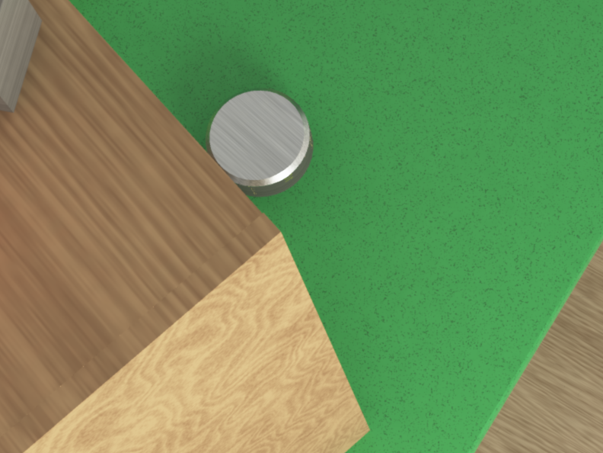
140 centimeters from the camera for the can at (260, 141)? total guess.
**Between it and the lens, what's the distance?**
116.2 centimeters.

